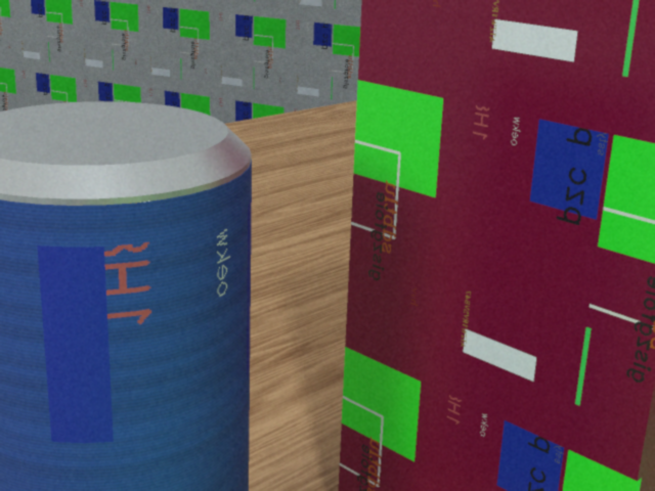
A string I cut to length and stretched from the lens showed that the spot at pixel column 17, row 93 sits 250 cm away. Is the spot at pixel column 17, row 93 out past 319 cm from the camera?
nope
